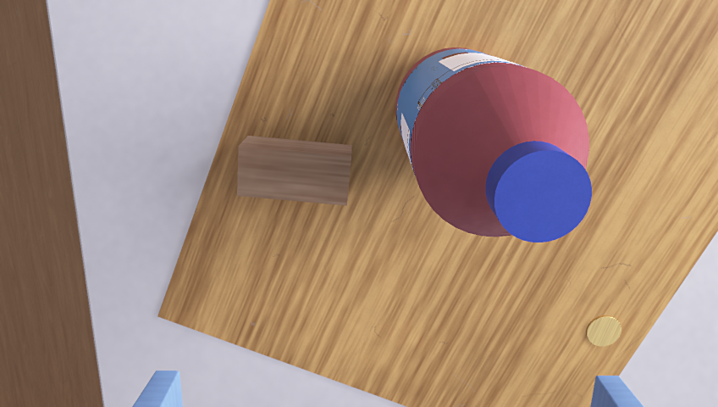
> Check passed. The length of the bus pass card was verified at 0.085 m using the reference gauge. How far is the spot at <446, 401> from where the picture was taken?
0.408 m
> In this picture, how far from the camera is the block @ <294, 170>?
0.322 m
